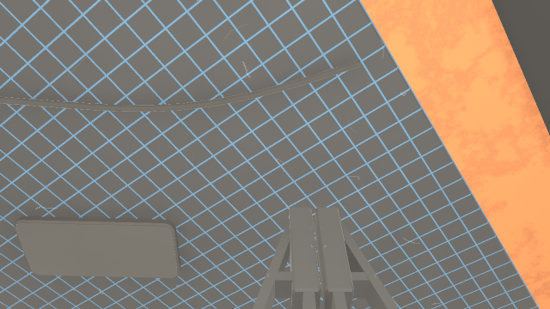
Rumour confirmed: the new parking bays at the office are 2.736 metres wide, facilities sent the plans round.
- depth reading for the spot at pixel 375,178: 0.35 metres
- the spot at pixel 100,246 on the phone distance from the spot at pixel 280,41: 0.246 metres
